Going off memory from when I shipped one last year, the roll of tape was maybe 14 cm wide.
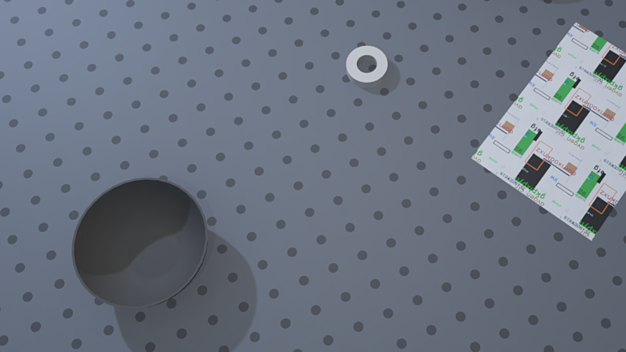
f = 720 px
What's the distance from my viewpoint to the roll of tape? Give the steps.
Real size ≈ 6.2 cm
Endpoints: (346, 67), (387, 67)
Size in the image = 387 - 346 = 41 px
Depth = focal length · real size / size in the image = 720 · 6.2 / 41 = 108.9 cm
